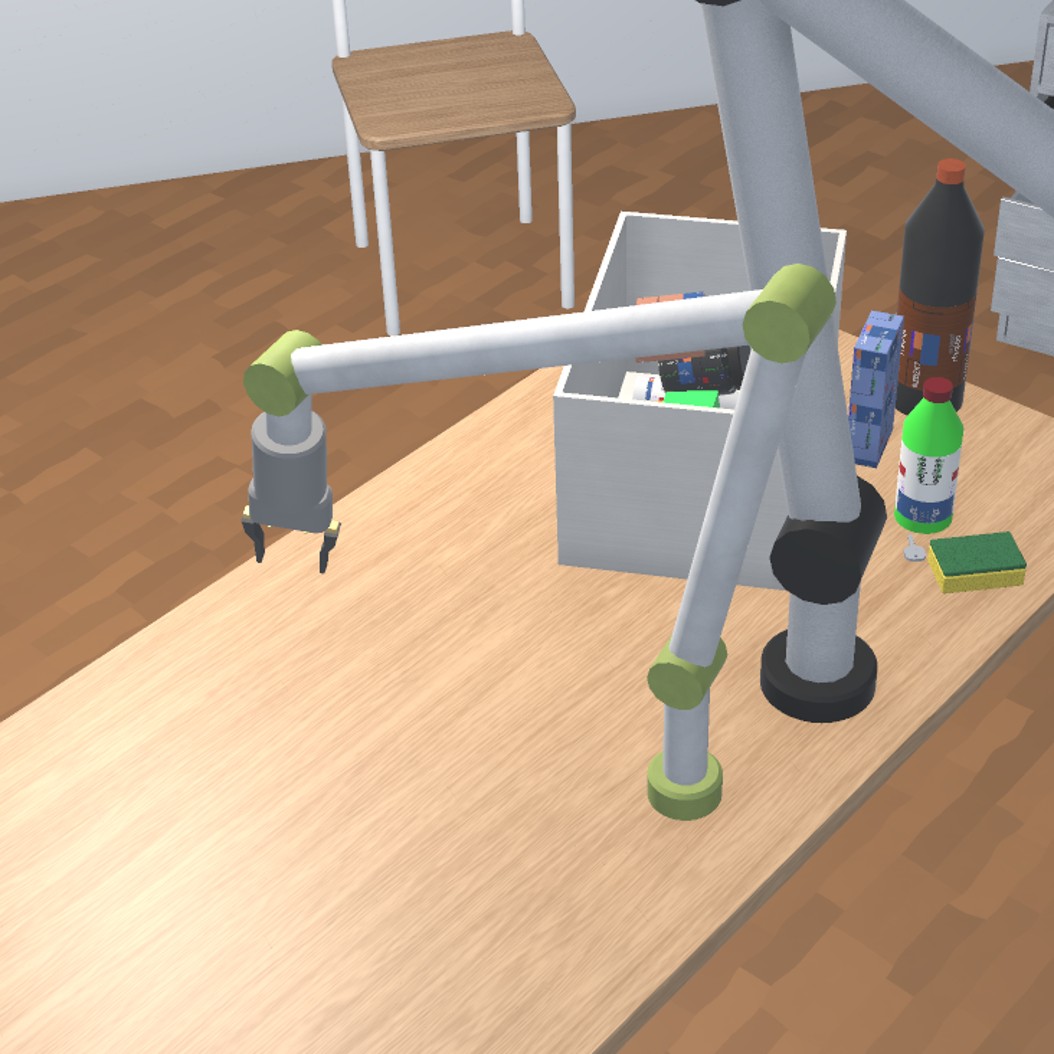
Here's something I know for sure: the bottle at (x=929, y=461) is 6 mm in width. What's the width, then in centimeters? About 6 cm, going by the photo. Is 6 mm a typo?
